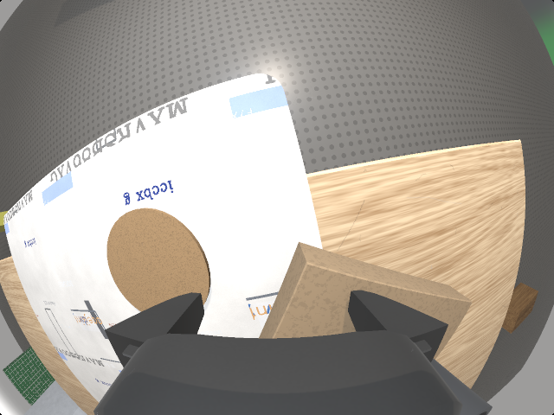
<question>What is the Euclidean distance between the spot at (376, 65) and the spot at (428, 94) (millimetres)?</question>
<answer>approx. 286 mm</answer>
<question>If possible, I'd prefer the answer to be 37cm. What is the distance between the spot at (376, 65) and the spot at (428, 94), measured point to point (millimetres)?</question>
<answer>approx. 286 mm</answer>
